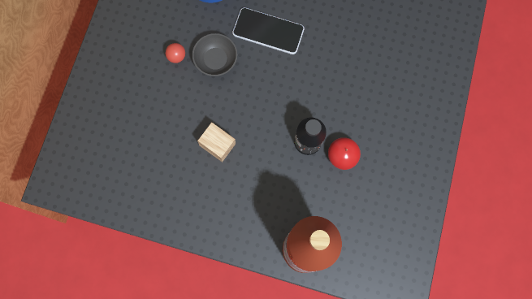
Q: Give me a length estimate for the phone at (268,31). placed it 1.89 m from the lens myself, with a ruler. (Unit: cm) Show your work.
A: Depth ≈ 189.0 cm (from the question)
Opposite edges: (236, 21), (299, 40)
Size in the image = √((299 − 236)² + (40 − 21)²) = 66 px
Focal length ≈ 670 px
Actual size = depth × size in the image ÷ focal length = 189.0 × 66 ÷ 670 = 18.6 cm
